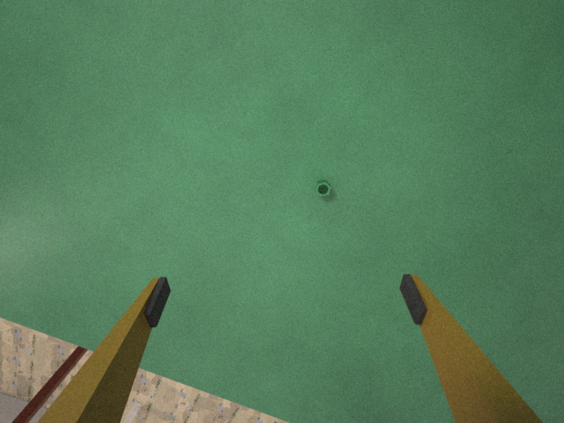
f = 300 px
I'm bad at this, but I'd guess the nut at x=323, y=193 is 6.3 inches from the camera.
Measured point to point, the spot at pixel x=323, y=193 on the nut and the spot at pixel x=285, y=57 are 3.4 inches apart.
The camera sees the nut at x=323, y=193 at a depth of 8.1 inches.
